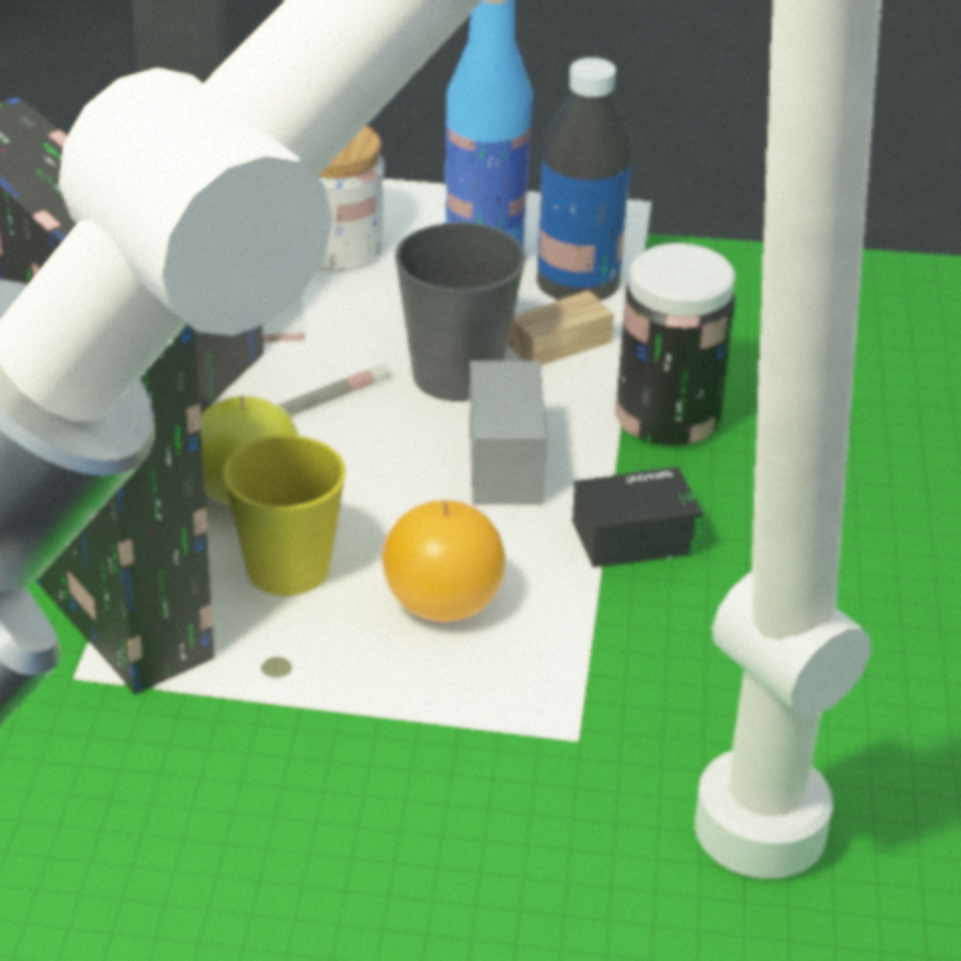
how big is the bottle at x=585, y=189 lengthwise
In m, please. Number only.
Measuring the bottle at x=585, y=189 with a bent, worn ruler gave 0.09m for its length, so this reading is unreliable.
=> 0.17
